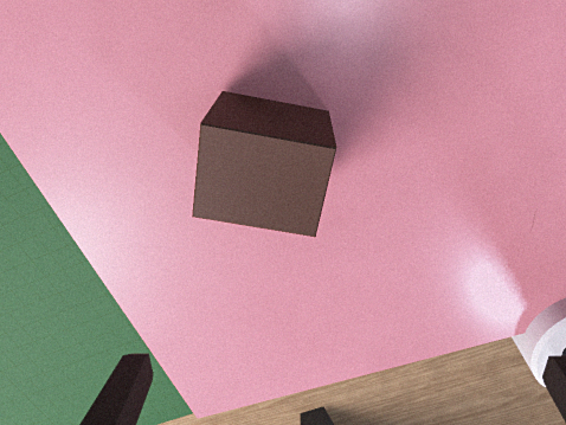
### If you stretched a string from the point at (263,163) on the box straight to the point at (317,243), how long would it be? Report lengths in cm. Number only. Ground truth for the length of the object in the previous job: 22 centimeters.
11.6

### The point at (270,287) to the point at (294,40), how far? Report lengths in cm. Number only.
17.4

